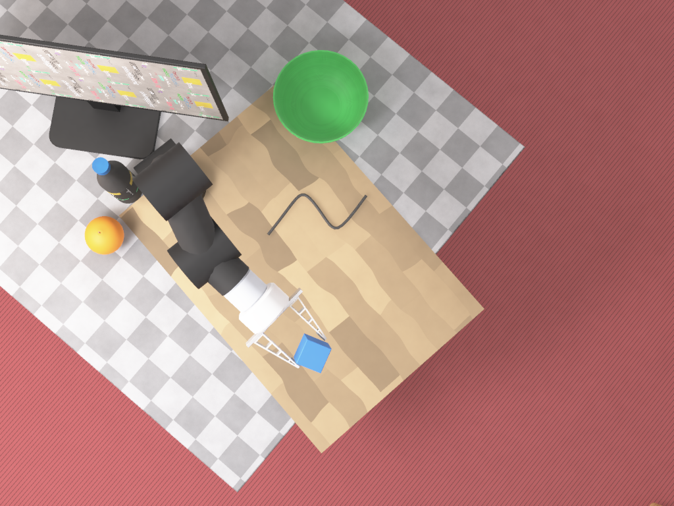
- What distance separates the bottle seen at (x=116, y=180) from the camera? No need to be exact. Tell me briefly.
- Relative to the camera, the bottle seen at (x=116, y=180) sits at a depth of 1.8 metres.
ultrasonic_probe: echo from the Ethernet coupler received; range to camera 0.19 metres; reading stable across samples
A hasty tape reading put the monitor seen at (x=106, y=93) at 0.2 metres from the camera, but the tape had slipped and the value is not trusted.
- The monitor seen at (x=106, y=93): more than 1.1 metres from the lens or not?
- yes
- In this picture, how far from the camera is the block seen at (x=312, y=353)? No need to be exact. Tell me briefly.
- In camera coordinates, the block seen at (x=312, y=353) has a depth of 1.6 metres.
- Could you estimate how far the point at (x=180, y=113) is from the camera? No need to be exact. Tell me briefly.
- The range from the camera to the point at (x=180, y=113) is 1.8 metres.
